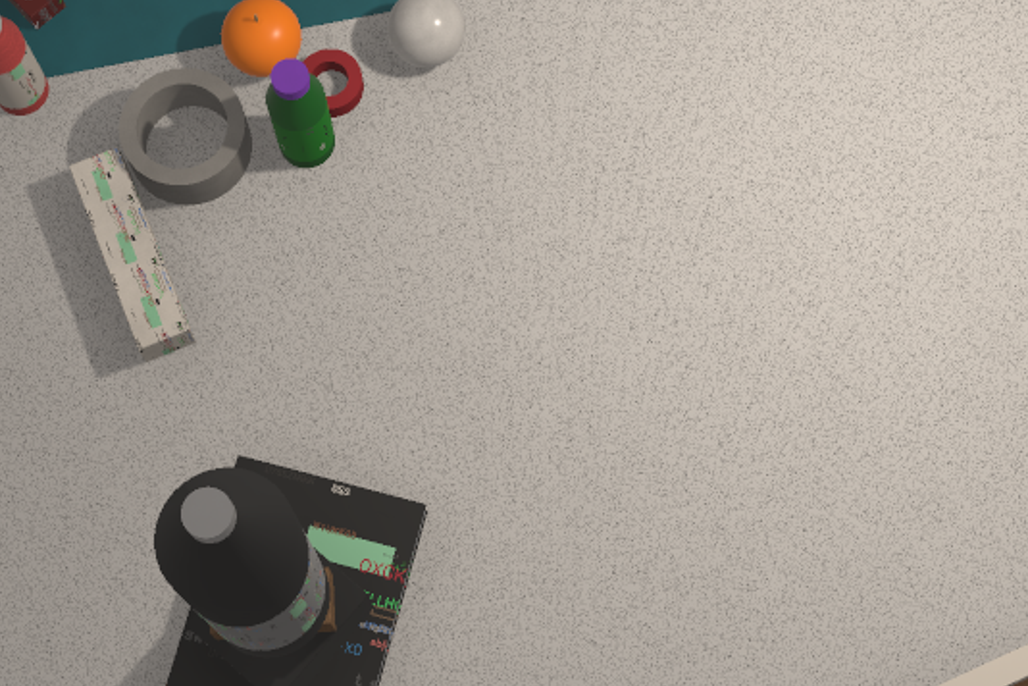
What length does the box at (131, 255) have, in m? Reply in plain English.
0.177 m end to end.
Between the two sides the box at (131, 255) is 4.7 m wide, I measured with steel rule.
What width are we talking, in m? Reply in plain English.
It looks closer to 0.044 m, so I'd double-check that 4.7 m.
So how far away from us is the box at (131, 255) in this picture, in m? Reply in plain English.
Approximately 1.617 m.
